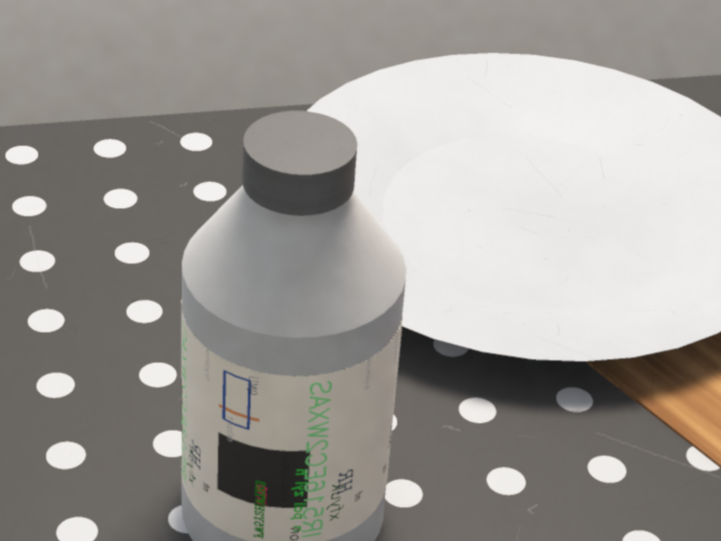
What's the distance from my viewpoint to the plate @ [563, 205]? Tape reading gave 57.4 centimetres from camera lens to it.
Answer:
57.4 centimetres
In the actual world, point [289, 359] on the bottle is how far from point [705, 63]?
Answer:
58.7 centimetres
